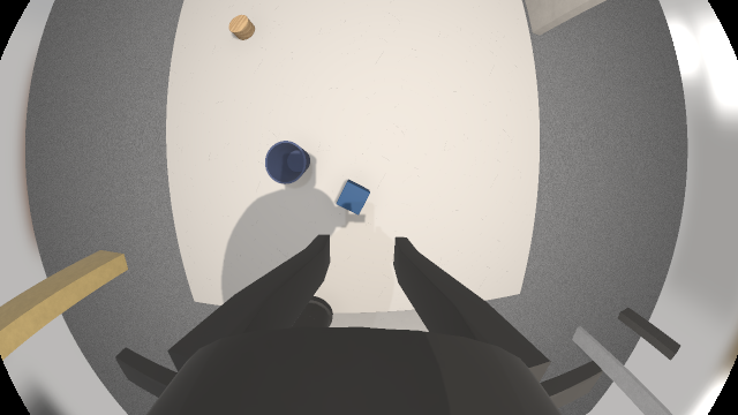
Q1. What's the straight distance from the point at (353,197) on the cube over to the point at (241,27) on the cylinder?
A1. 39.2 centimetres

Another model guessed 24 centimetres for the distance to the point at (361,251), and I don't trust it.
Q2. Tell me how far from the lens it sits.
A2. 47.3 centimetres

